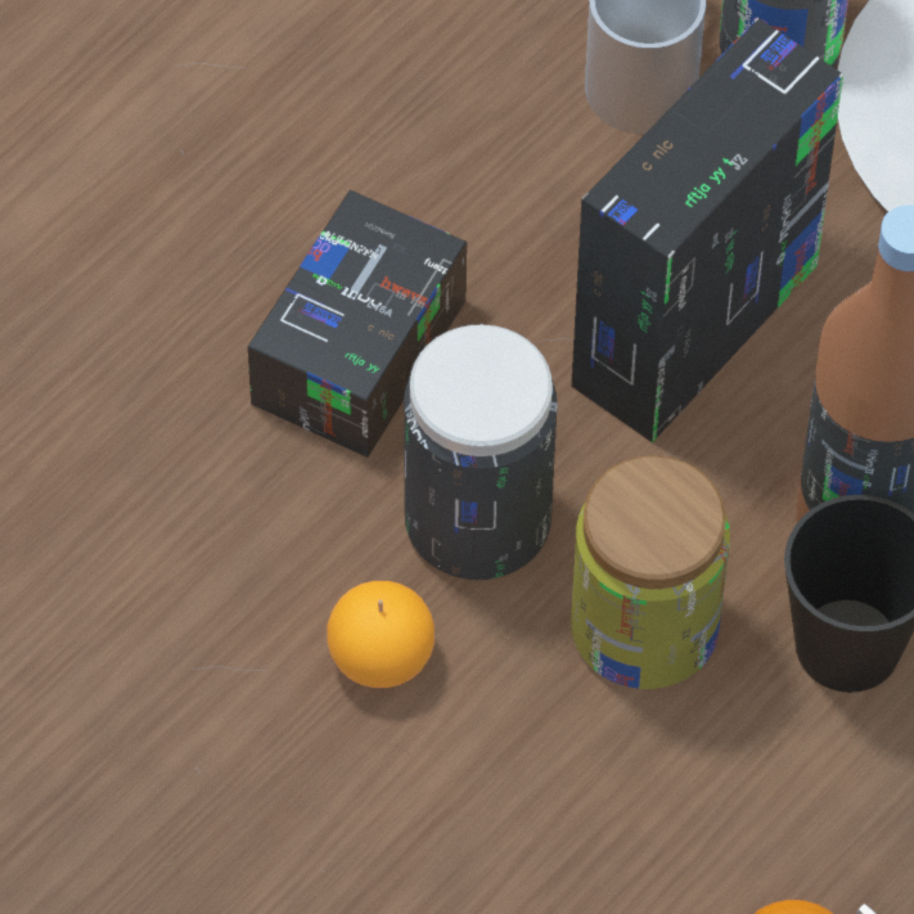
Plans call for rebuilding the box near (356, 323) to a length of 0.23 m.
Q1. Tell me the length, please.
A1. 0.14 m

